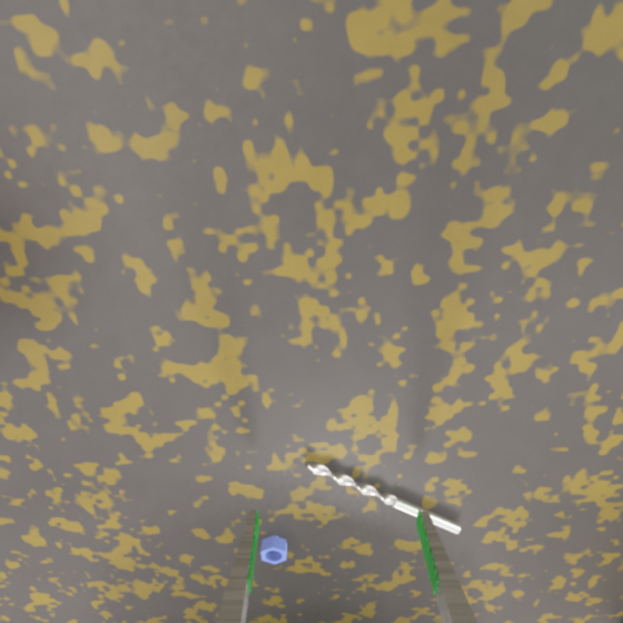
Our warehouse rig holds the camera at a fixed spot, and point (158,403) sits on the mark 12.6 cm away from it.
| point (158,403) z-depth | 12.6 cm. |
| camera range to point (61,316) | 11.2 cm. |
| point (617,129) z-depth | 8.8 cm. |
